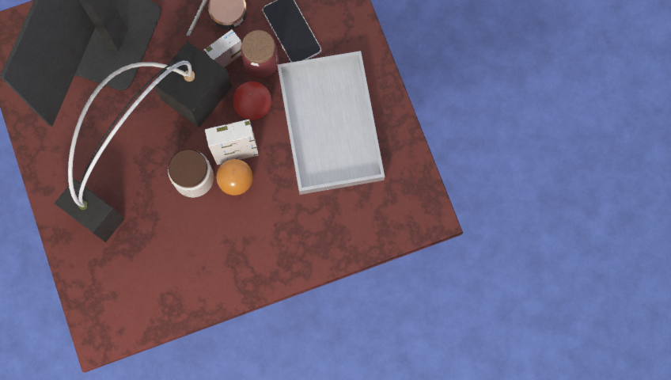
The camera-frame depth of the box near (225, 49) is 2.21 m.
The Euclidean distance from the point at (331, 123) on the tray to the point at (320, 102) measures 0.05 m.
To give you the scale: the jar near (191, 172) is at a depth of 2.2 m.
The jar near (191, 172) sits 2.2 m from the camera.
